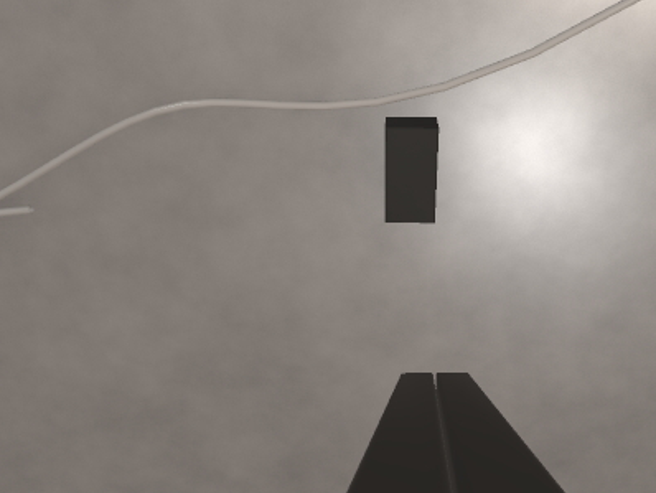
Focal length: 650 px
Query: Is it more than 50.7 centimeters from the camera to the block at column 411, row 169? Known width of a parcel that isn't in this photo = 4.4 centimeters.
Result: no
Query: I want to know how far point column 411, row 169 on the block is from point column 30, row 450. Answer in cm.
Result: 39.3 centimeters
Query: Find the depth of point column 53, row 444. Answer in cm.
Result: 55.3 centimeters
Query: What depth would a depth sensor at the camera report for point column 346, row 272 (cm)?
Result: 45.2 centimeters
